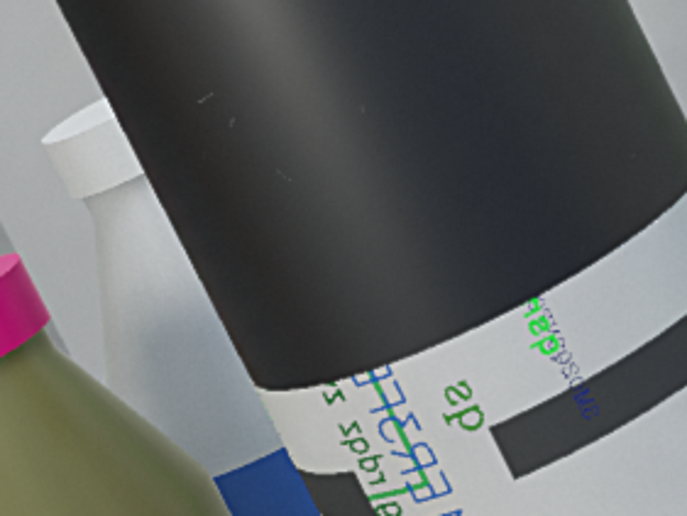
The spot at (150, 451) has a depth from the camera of 0.899 m.
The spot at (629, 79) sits 0.796 m from the camera.
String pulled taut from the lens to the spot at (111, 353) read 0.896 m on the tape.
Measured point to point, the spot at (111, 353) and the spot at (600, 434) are 0.195 m apart.
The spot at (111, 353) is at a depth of 0.896 m.
